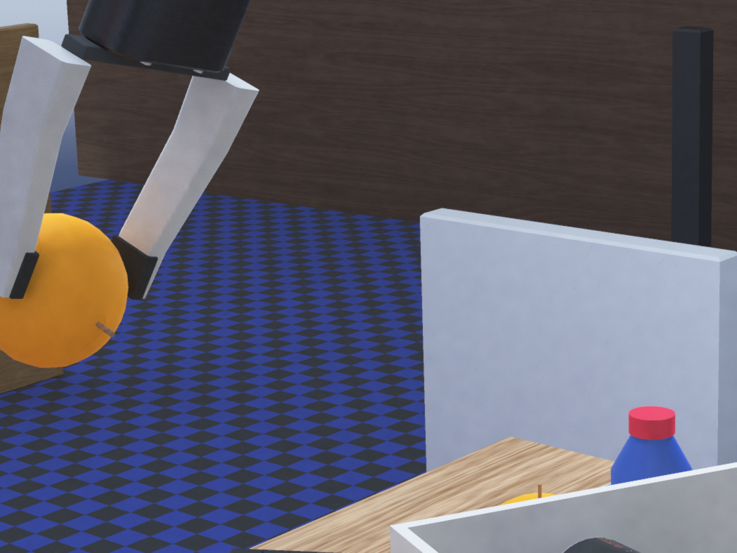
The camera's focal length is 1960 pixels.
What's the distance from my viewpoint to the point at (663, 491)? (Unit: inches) The depth is 46.6 inches.
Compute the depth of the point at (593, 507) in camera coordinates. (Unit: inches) I'd say 45.9 inches.
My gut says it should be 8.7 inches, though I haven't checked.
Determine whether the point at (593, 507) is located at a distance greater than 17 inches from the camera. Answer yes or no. yes
